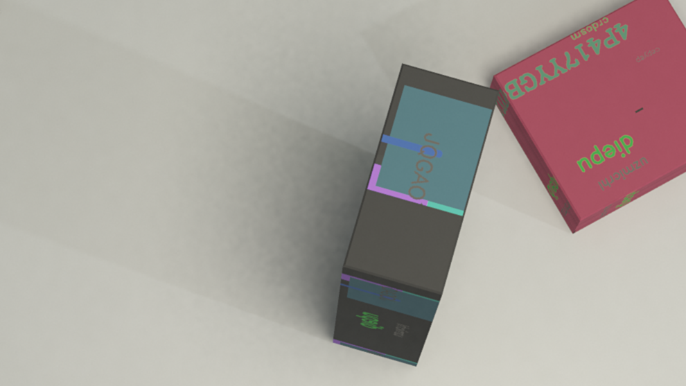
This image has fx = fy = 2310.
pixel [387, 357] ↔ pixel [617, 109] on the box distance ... 15 cm.
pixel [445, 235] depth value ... 88 cm.
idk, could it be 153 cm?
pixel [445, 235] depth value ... 88 cm.
